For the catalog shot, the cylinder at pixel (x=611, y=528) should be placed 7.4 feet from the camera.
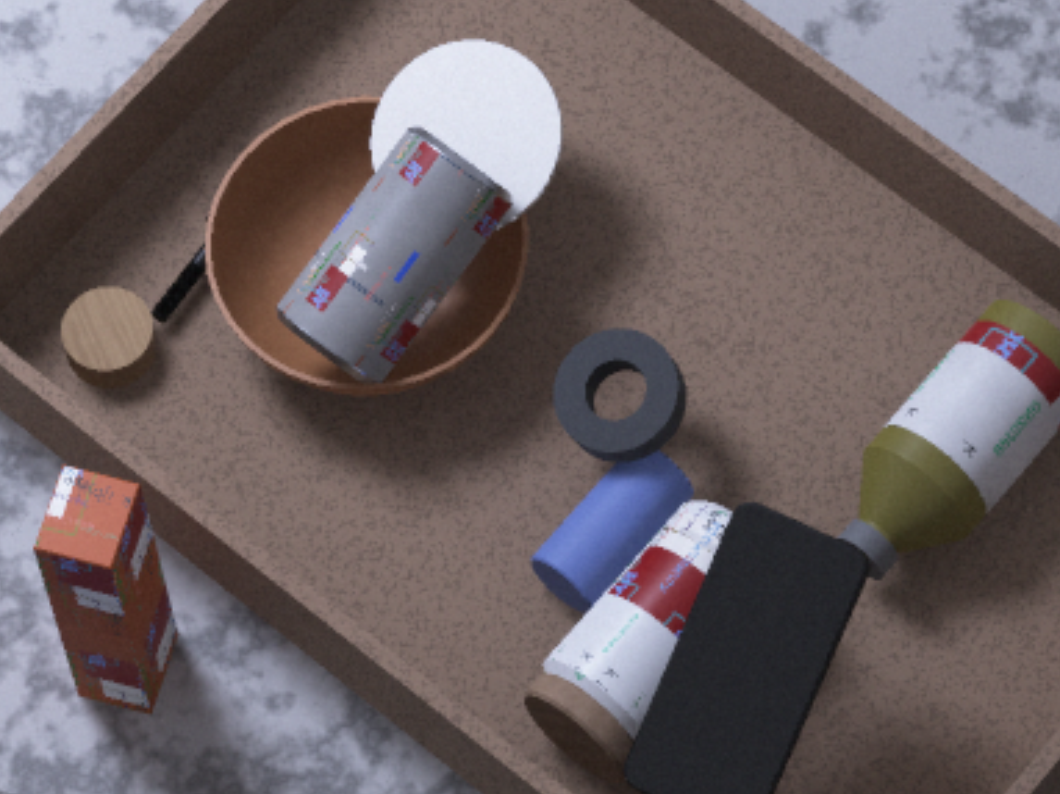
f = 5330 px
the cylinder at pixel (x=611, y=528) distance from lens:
8.8 feet
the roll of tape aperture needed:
0.2 feet
